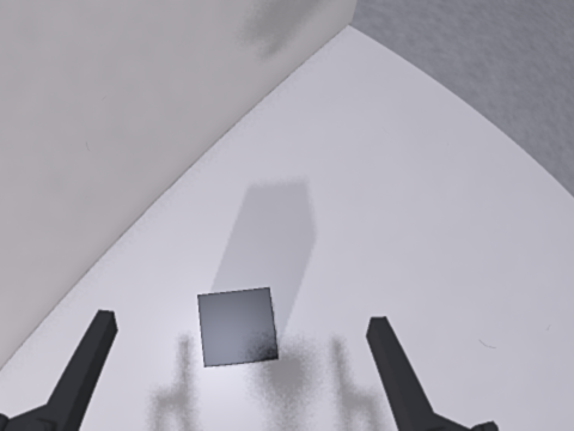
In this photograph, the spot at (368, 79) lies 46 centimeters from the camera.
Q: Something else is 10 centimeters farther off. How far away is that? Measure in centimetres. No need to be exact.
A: 56
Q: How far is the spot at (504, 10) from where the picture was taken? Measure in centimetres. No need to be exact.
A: 253
